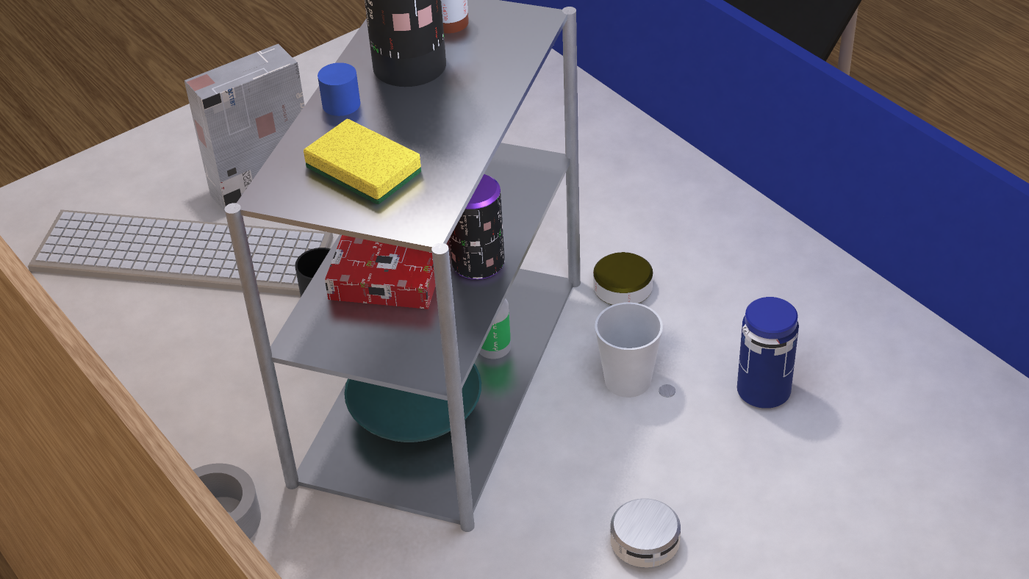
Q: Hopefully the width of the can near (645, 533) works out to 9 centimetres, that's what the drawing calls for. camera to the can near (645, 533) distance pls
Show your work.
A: Real span: about 8.4 cm
Edge pixels: (610, 533), (680, 533)
Apparent span = 680 - 610 = 70 px
Focal length: about 1550 px
Distance from the camera = focal length * real span / apparent span = 1550 * 8.4 / 70 = 186.0 cm
